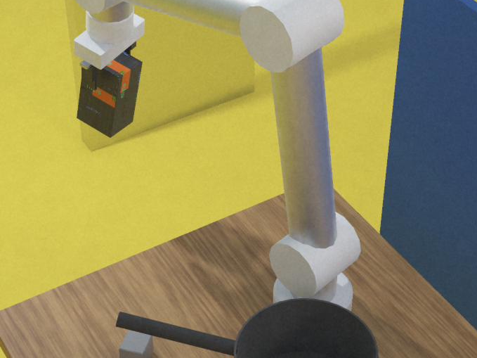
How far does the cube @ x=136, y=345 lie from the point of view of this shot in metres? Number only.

1.62

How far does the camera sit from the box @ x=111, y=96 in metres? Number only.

1.82

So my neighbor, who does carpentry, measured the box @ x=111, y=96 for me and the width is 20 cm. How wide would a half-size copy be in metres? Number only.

0.1

